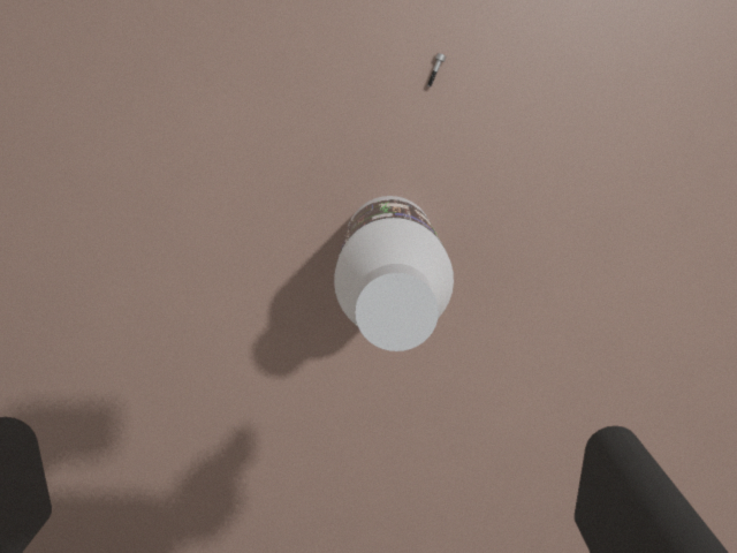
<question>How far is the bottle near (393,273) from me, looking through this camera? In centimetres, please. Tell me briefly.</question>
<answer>It's 18.7cm away.</answer>
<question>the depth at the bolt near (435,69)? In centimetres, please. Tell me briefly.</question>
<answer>Somewhere near 28.4cm.</answer>
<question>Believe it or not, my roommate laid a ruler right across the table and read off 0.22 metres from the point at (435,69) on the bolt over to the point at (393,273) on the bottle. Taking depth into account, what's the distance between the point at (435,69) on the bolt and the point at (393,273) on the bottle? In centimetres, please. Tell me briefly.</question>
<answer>You said it's 22cm.</answer>
